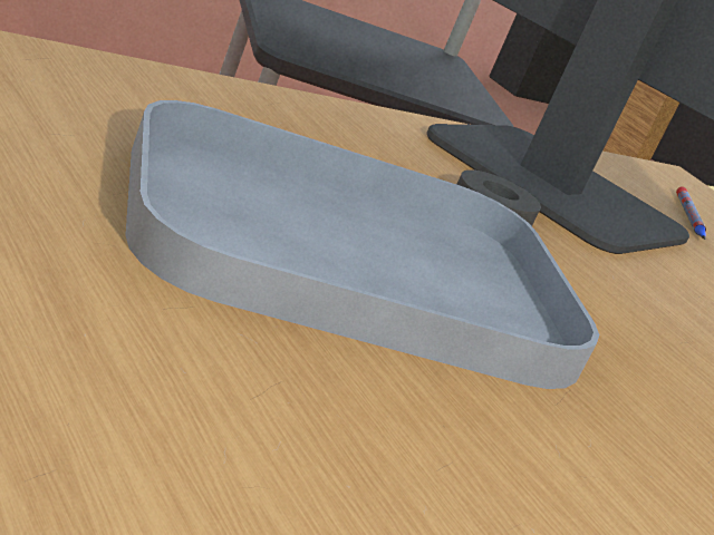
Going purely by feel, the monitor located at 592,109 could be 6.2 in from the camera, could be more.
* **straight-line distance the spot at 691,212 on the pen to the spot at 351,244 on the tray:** 19.9 in
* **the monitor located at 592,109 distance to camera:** 40.5 in
